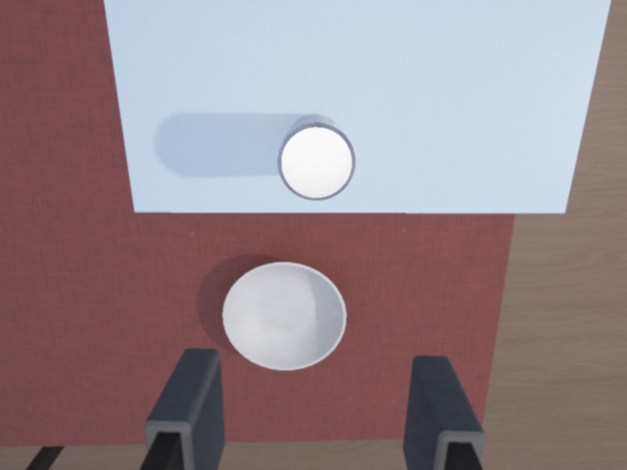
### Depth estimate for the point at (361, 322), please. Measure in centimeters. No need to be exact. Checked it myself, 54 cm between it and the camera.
54 cm.

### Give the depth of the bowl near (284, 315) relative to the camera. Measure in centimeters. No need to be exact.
53 cm.

